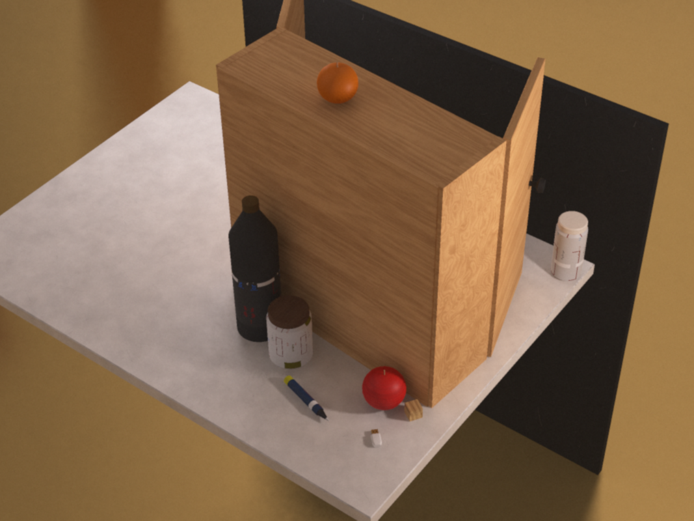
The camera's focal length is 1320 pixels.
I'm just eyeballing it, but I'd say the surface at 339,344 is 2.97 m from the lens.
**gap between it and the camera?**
About 2.46 m

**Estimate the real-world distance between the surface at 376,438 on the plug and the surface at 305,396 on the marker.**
About 0.16 m

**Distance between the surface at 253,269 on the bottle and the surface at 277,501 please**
About 1.12 m

